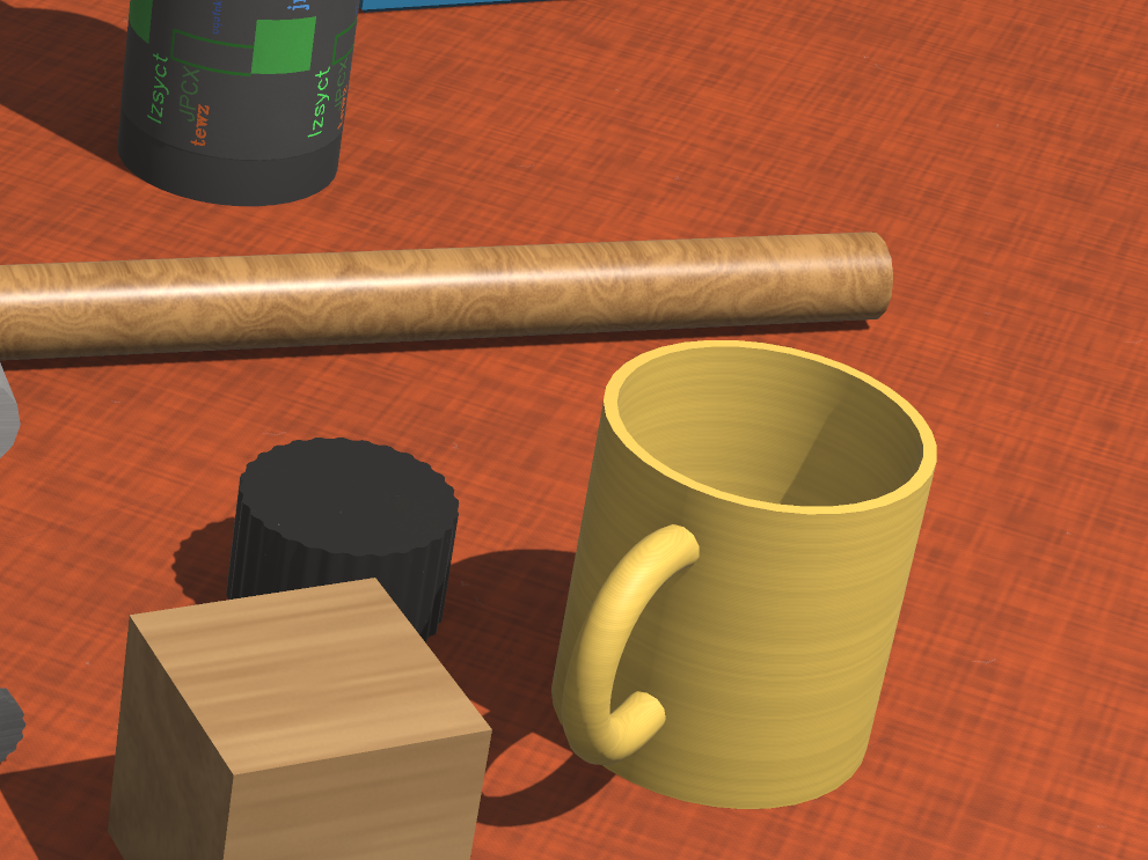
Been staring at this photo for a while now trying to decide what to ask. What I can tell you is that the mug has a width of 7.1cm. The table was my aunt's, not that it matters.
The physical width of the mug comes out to 7.1cm.
